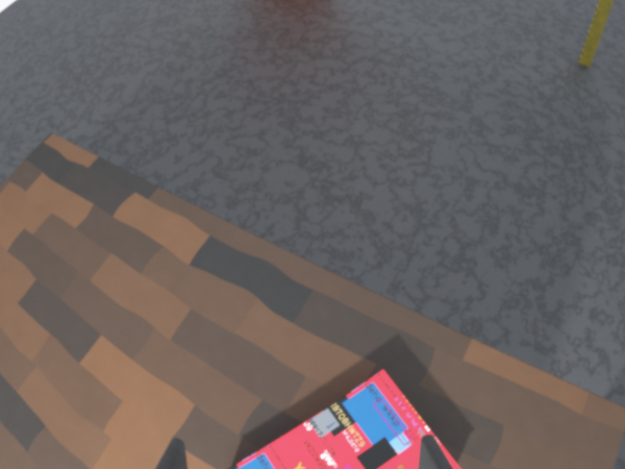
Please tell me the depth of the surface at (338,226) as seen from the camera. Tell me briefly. Depth: 61.9 in.
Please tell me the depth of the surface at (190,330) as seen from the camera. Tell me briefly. I'd estimate 18.1 in.
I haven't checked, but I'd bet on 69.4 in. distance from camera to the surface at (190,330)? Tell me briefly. Estimated at 18.1 in.
